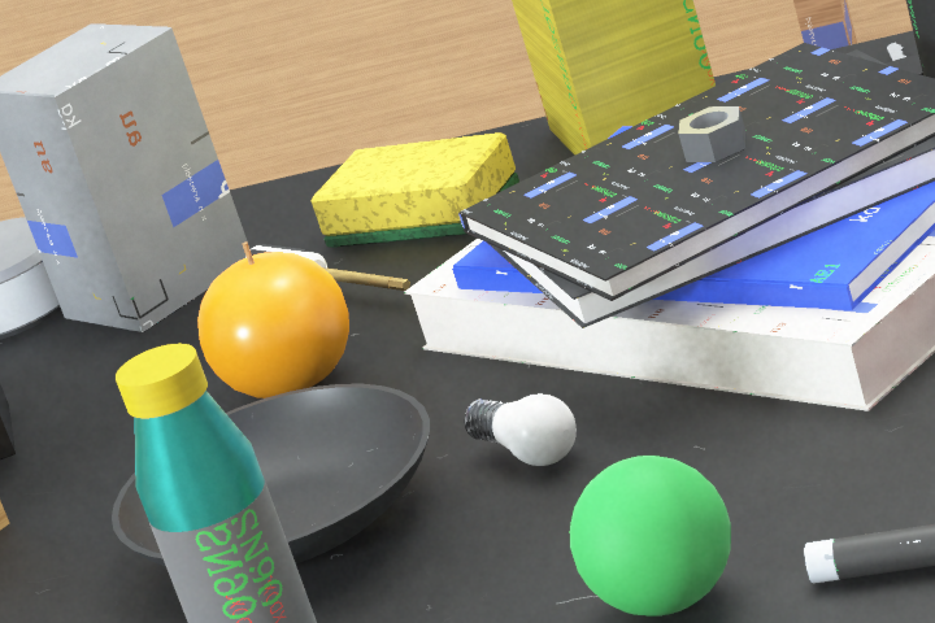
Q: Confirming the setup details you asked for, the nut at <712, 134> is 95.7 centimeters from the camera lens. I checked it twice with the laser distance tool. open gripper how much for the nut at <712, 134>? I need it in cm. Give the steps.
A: Depth ~ 95.7 cm, as given
Endpoints: (682, 142), (743, 126)
Apparent size = sqrt((743 - 682)**2 + (142 - 126)**2) = 63 px
Focal length ~ 2760 px
True size = depth * apparent size / focal length = 95.7 * 63 / 2760 = 2.2 cm
